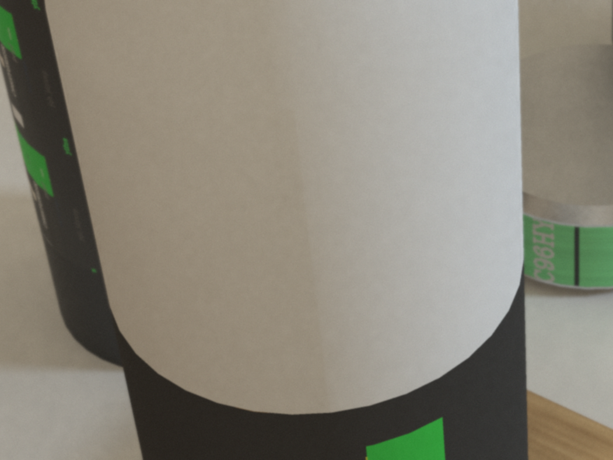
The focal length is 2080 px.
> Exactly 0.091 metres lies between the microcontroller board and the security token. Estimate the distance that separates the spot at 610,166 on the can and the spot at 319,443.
0.242 metres
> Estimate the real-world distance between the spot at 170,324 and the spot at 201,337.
0.007 metres
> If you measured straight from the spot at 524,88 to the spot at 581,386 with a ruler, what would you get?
0.103 metres
